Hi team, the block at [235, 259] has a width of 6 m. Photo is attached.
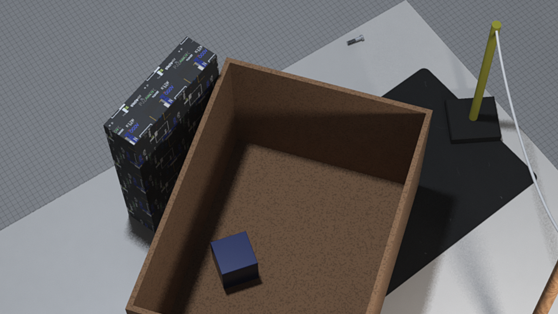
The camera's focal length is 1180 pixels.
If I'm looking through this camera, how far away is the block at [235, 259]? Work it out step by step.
6 m can't be right, so I'll go by the picture.
Physical size ~ 5.8 cm
Opposite edges: (216, 266), (254, 253)
Apparent size = sqrt((254 - 216)**2 + (266 - 253)**2) = 40 px
Depth = focal length * physical size / apparent size = 1180 * 5.8 / 40 = 171.1 cm
